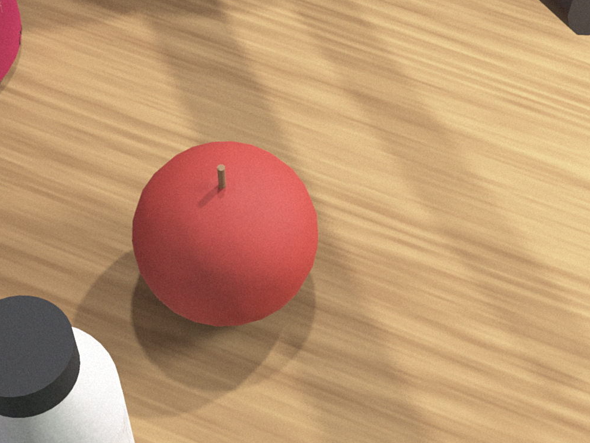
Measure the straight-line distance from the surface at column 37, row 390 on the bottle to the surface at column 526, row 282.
20.4 cm
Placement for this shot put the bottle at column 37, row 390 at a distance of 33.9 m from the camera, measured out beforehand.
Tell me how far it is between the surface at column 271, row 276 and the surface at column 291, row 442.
I'd say 5.9 cm.
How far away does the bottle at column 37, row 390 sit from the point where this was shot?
That 33.9 m doesn't fit this picture. I'd estimate 33.9 cm.
